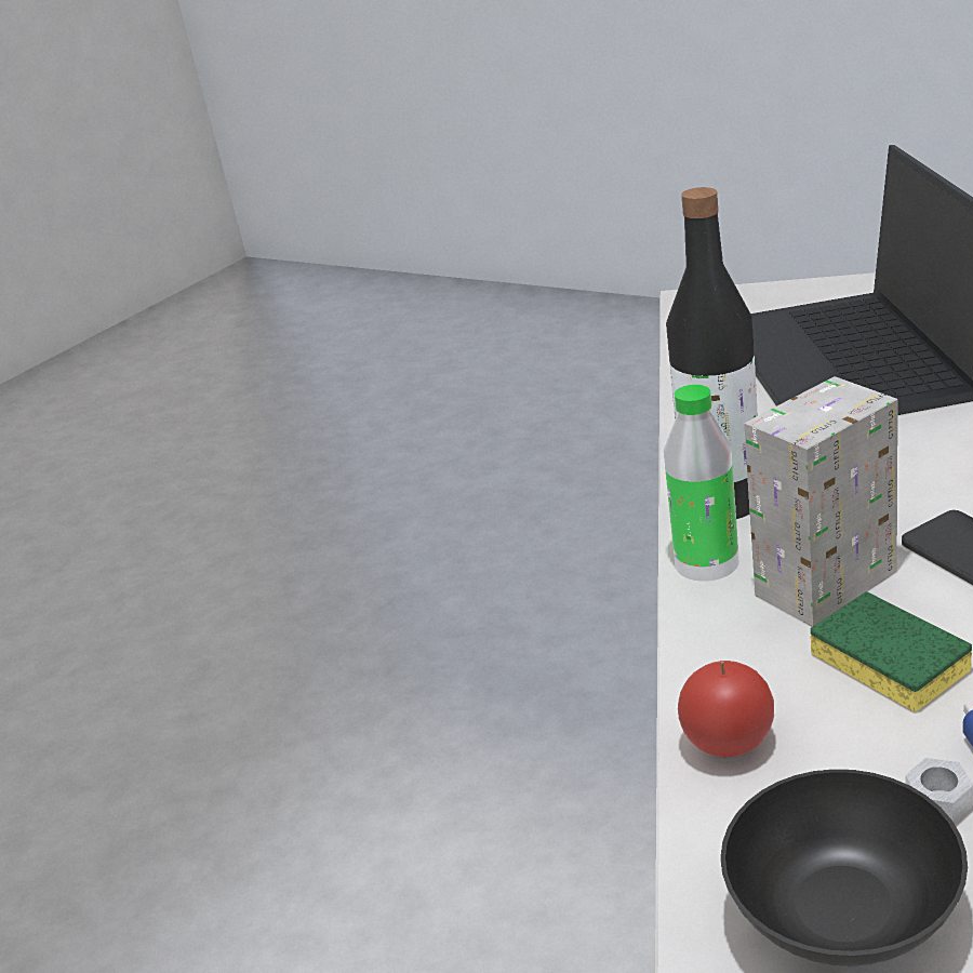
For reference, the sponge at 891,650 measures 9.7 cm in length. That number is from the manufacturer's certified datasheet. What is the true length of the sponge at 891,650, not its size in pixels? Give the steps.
Actual size = 9.7 cm (your figure)
No estimate is needed, so the answer is 9.7 cm.
